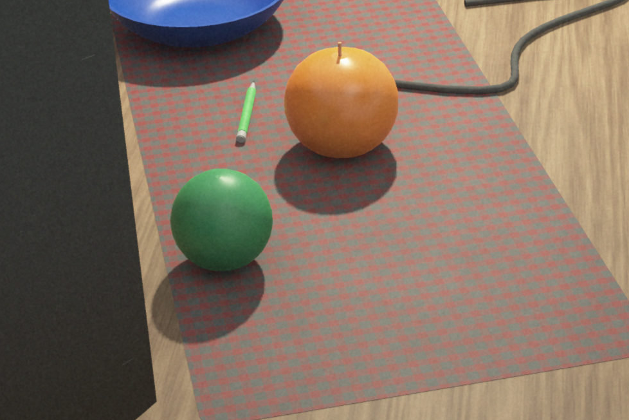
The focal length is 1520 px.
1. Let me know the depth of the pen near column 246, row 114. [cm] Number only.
115.5
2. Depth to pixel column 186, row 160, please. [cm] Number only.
111.6
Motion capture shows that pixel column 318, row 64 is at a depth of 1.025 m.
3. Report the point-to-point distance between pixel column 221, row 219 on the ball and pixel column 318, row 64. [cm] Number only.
16.5
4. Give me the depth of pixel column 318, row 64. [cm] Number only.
102.5
